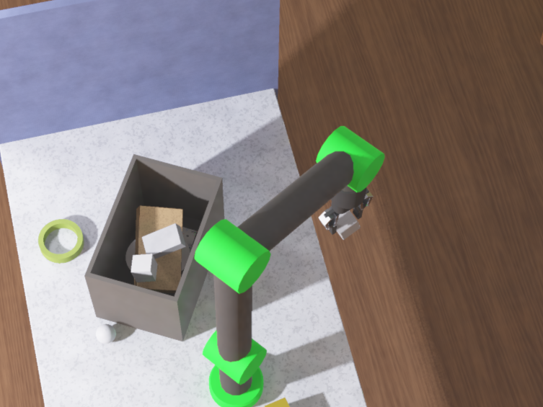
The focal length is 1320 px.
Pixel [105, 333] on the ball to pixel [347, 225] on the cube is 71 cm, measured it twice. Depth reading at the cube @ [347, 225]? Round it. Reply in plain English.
The depth is 336 cm.
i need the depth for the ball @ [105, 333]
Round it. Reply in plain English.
The depth is 350 cm.
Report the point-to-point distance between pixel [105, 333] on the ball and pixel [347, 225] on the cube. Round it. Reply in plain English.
Based on your figure, 71 cm.
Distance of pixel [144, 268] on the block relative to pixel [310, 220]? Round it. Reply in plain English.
I get 56 cm.
